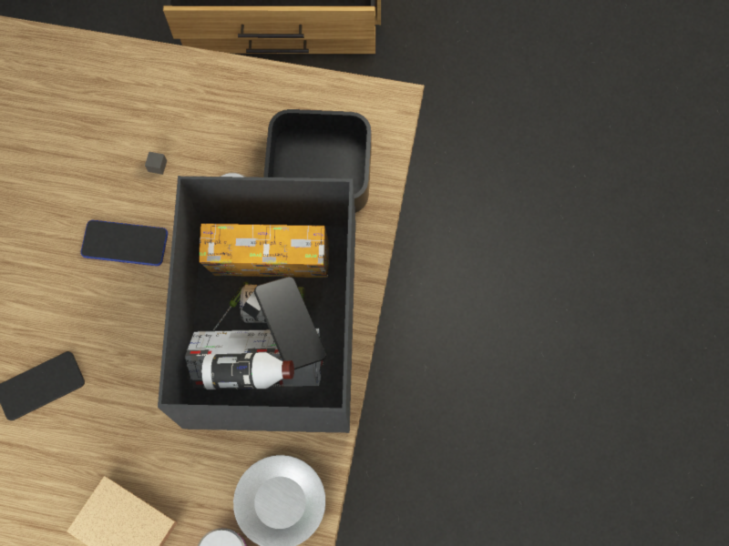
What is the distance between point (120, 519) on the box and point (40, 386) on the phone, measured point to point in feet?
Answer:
1 ft
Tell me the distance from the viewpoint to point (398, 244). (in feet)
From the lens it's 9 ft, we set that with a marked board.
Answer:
9 ft
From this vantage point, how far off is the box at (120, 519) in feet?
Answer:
6.1 ft
